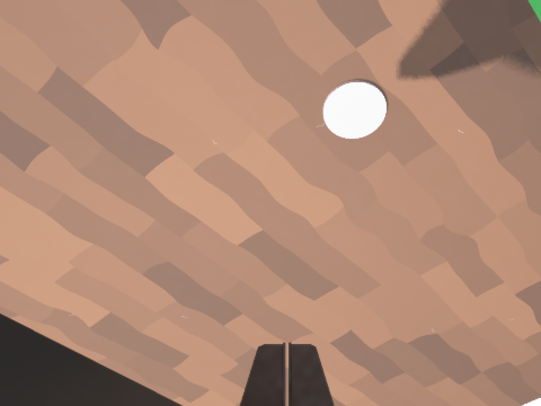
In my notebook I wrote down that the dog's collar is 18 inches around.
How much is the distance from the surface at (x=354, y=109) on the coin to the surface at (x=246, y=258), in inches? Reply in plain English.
It comes to 4 inches.
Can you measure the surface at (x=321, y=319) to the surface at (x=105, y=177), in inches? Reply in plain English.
My estimate is 5 inches.
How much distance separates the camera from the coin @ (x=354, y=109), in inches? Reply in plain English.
It's 8 inches away.
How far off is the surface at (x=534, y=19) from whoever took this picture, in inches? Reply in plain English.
That's 7 inches.
